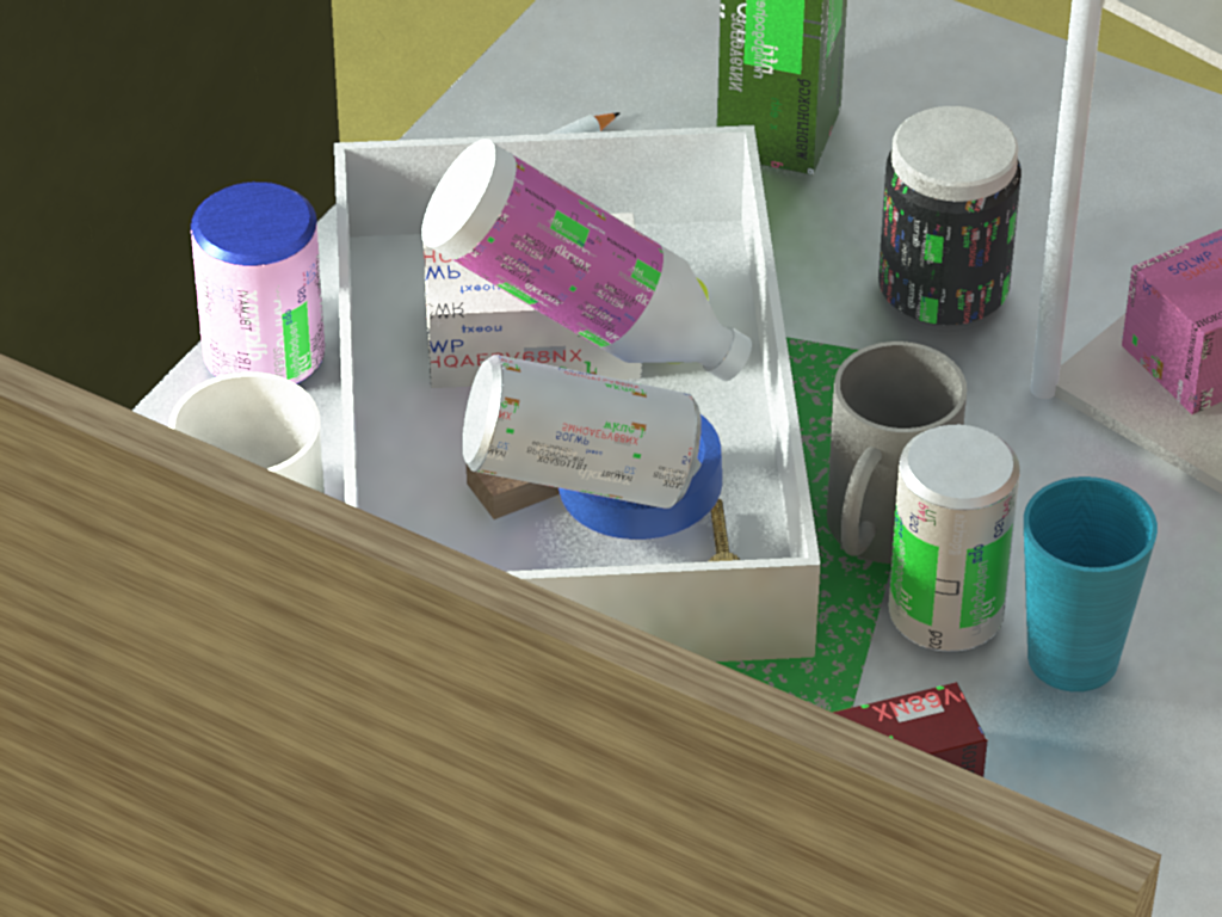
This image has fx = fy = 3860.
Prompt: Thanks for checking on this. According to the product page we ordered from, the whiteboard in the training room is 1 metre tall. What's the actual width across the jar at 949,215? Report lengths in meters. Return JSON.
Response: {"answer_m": 0.08}

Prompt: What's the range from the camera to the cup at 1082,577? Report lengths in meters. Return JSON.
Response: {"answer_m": 2.08}

